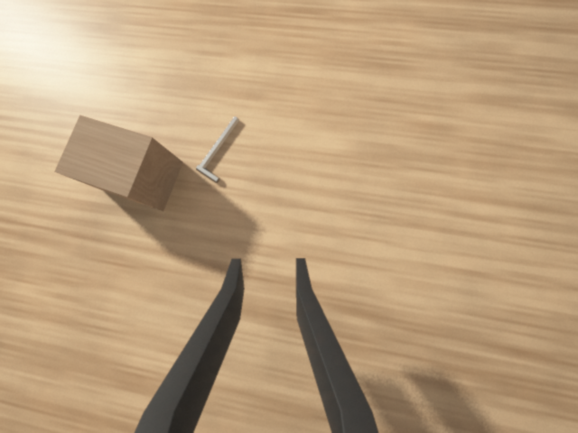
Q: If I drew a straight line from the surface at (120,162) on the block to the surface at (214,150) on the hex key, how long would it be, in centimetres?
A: 5.8 cm
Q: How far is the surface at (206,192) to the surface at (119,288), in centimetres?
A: 8 cm
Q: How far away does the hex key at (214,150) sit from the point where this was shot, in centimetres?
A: 22.4 cm
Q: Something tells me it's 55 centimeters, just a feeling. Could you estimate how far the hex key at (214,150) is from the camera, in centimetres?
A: 22.4 cm
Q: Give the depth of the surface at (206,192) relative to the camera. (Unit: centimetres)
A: 22.3 cm
